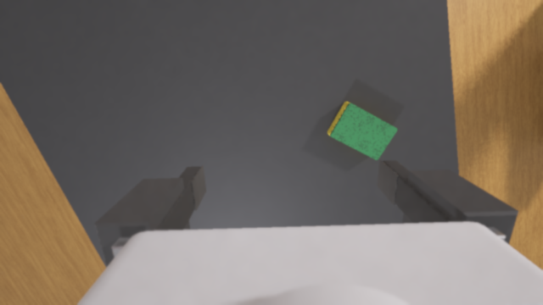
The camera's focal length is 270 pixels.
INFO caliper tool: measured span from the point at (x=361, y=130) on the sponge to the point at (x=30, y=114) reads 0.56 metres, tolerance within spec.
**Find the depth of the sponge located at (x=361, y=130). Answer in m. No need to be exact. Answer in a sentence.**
Measured from the camera, the sponge located at (x=361, y=130) is 0.45 metres away.

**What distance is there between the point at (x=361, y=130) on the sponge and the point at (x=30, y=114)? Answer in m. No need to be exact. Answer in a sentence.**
The segment joining the point at (x=361, y=130) on the sponge and the point at (x=30, y=114) has a length of 0.56 metres.

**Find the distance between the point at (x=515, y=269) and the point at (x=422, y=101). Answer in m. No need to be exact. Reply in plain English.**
Straight-line distance, the point at (x=515, y=269) to the point at (x=422, y=101): 0.46 metres.

